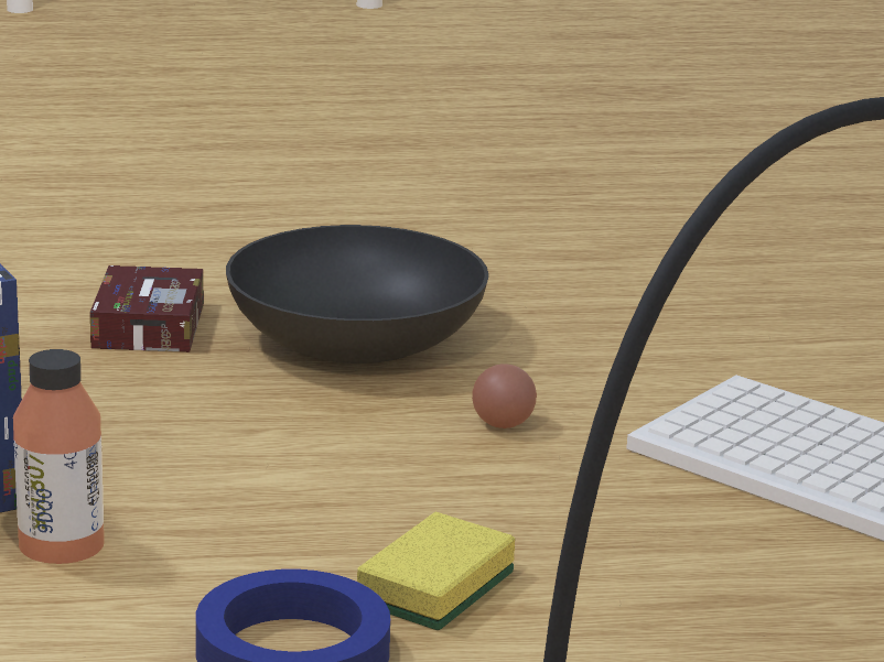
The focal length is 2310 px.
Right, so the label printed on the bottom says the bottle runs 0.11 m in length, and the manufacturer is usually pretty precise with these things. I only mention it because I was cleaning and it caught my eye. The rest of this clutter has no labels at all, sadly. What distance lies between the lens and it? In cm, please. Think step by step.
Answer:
Physical size = 11.0 cm (your figure)
Edges: (54, 349), (61, 563)
Size in the image = √((61 − 54)² + (563 − 349)²) = 214 px
Distance = focal length × physical size / size in the image = 2310 × 11.0 / 214 = 118.7 cm
